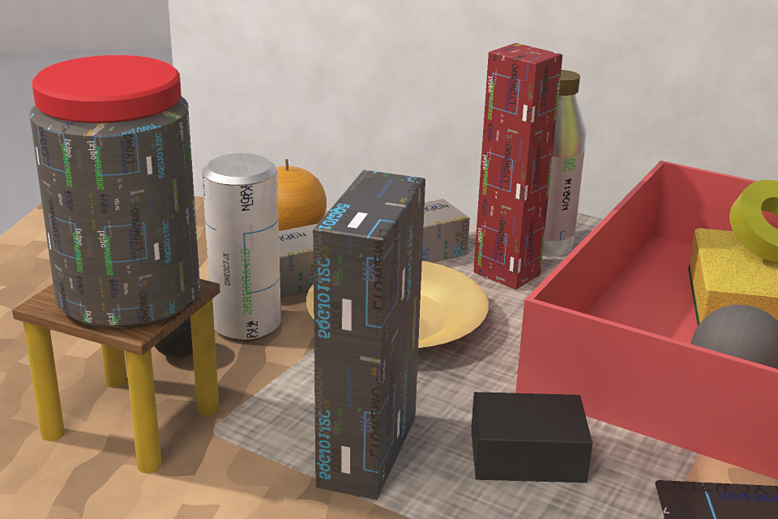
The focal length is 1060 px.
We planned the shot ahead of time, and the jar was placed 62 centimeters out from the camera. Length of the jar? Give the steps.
Depth = 62.0 cm, as given
Opposite edges: (101, 55), (138, 326)
Size in pixels = √((138 - 101)² + (326 - 55)²) = 274 px
True size = depth · size in pixels / focal length = 62.0 · 274 / 1060 = 16.0 cm
